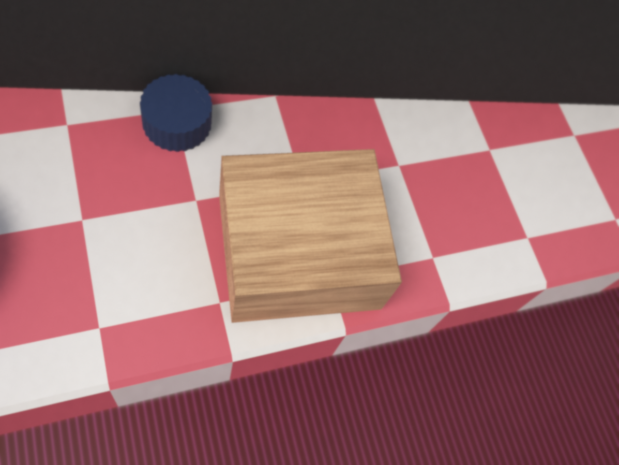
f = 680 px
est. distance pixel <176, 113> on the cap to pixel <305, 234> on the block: 6.9 cm
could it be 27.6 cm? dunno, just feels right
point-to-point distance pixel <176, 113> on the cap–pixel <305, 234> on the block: 6.9 cm
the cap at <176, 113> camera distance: 24 cm
